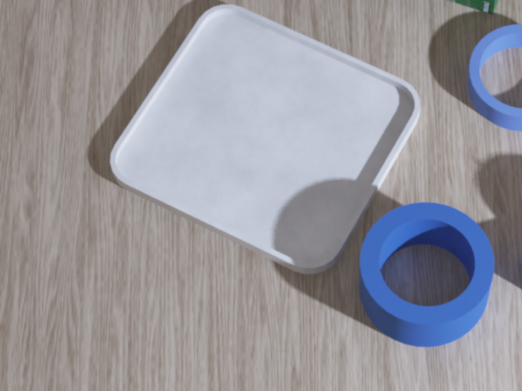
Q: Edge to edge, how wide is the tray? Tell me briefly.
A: I'd estimate 0.22 meters.
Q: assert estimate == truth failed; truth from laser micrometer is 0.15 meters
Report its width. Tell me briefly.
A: 0.15 meters wide.
